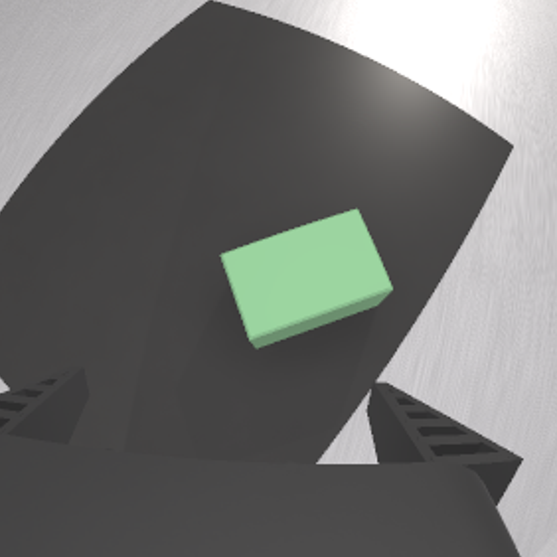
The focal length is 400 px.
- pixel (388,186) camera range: 288 mm.
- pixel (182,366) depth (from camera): 256 mm.
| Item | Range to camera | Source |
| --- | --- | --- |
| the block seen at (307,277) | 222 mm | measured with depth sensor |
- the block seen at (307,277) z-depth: 222 mm.
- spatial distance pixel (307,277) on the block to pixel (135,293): 129 mm.
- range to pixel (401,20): 349 mm.
